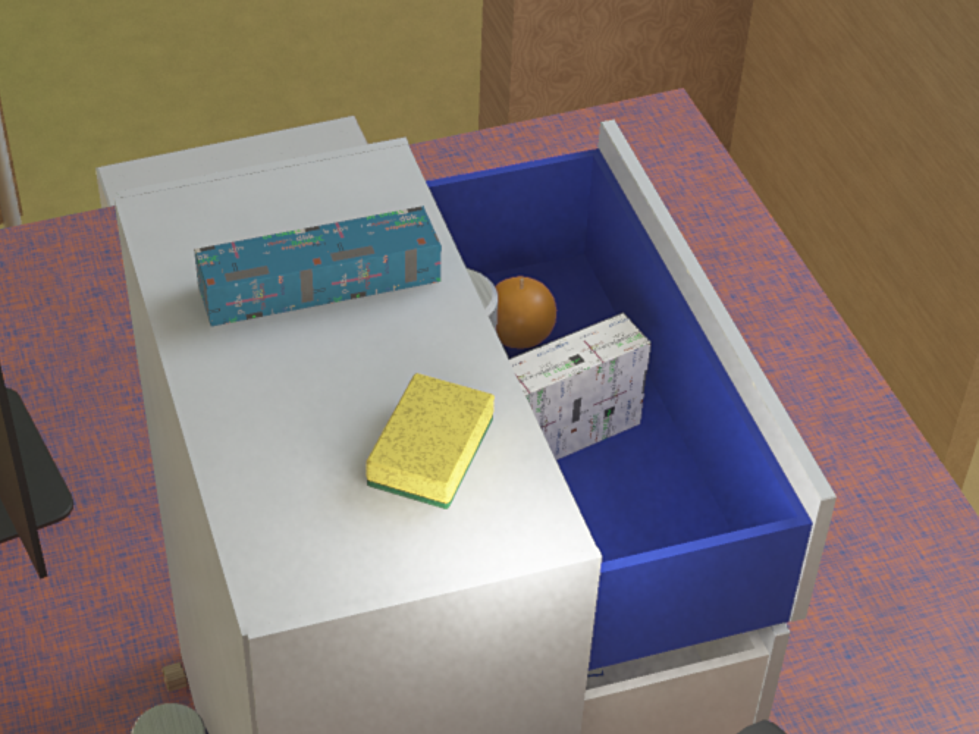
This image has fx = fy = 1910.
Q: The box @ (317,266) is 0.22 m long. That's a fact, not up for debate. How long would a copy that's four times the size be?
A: That comes to 0.88 m.
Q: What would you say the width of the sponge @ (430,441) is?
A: 0.08 m wide.
